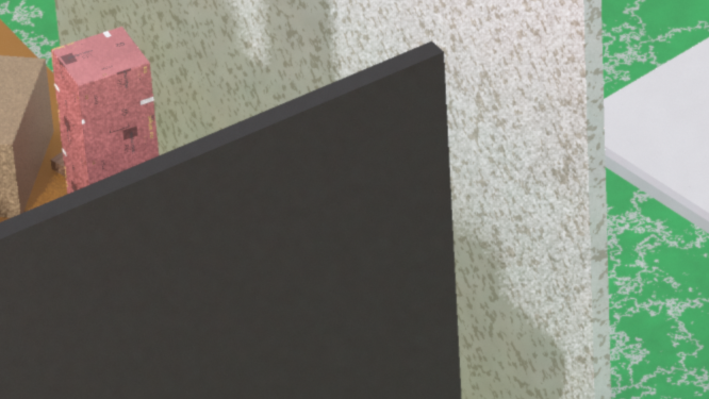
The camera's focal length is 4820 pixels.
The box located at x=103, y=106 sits 15.7 ft from the camera.
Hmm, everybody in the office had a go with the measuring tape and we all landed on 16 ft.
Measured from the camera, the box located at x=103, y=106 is 16 ft away.
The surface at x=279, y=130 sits 14 ft from the camera.
